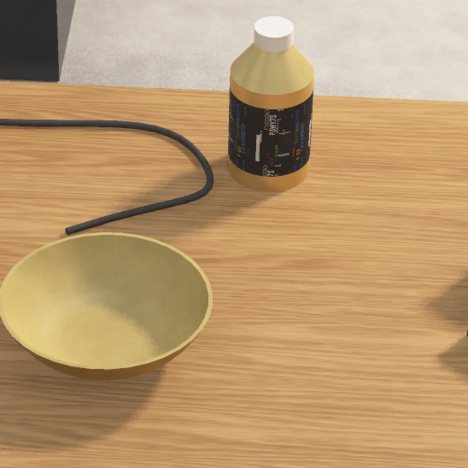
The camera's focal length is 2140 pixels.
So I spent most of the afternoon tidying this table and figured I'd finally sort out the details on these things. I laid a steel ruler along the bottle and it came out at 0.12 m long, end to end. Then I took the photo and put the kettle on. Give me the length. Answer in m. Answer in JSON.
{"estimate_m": 0.12}
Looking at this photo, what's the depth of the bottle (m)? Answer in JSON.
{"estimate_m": 1.4}
